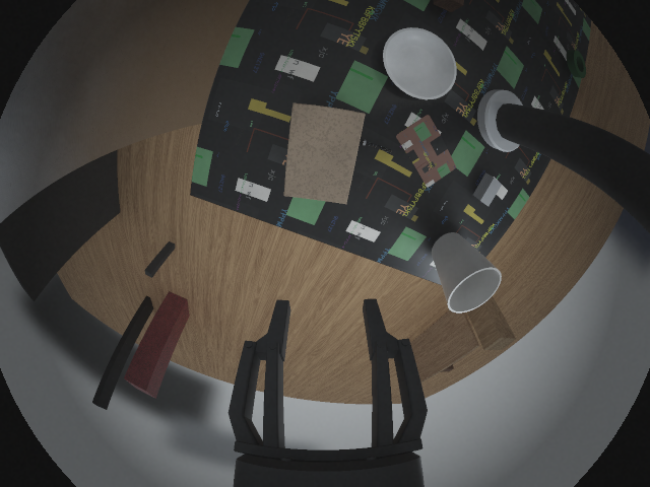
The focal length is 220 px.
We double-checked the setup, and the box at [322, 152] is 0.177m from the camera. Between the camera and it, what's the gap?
0.177m
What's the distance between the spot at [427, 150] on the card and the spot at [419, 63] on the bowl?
approx. 0.116m
